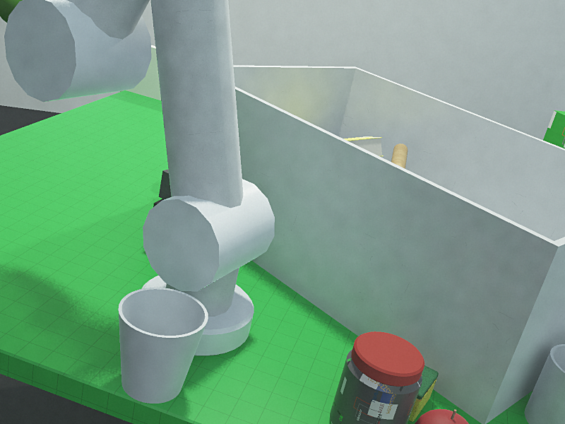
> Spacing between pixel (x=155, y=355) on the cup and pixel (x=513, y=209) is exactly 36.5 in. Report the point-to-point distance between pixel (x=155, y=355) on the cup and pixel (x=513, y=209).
36.5 in
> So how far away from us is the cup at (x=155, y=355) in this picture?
32.9 in
